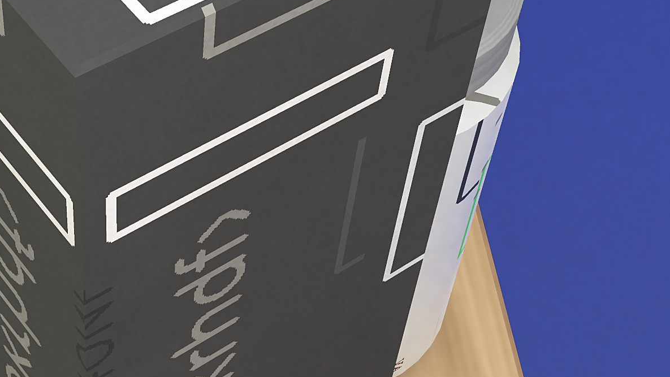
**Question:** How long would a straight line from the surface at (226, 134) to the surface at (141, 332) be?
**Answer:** About 3.7cm, straight-line.

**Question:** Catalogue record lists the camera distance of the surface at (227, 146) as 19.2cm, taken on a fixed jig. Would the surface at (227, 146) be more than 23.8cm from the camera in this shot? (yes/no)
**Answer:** no

